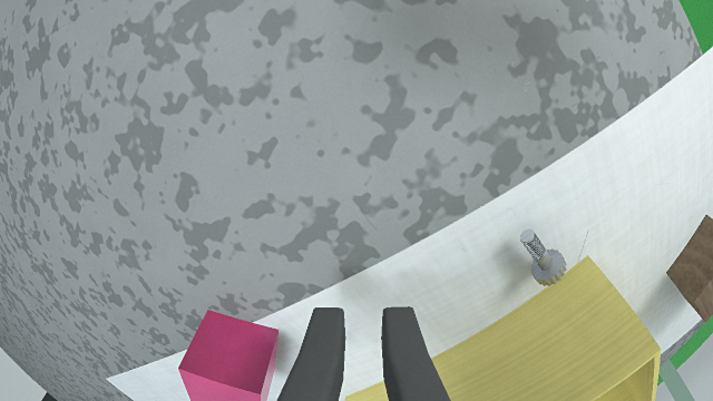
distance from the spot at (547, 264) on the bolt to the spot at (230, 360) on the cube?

Approx. 131mm

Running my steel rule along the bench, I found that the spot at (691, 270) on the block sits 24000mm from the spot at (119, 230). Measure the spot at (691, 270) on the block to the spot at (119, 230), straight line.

It looks closer to 301mm, so I'd double-check that 24000mm.

